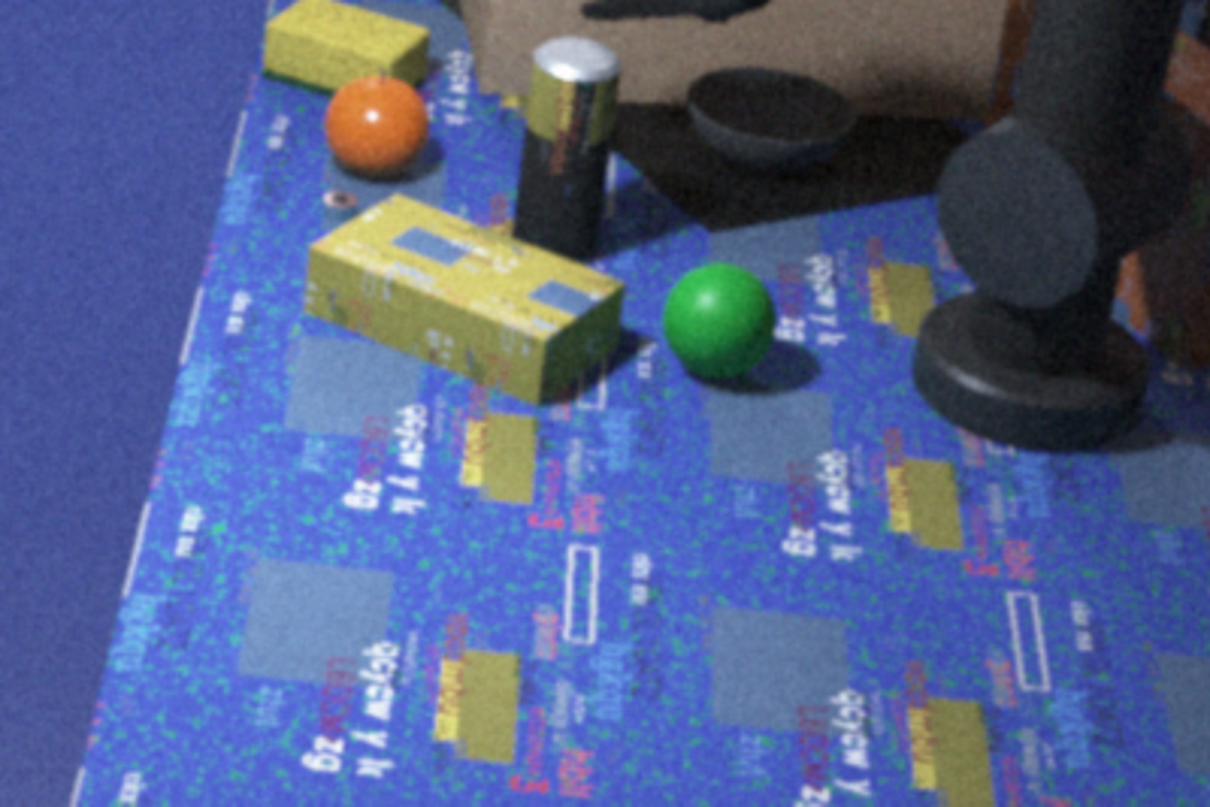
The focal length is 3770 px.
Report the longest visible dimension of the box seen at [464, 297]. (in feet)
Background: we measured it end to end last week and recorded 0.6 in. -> 0.6 in can't be right. It looks like about 0.6 feet.
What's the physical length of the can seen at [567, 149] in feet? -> Approximately 0.4 feet
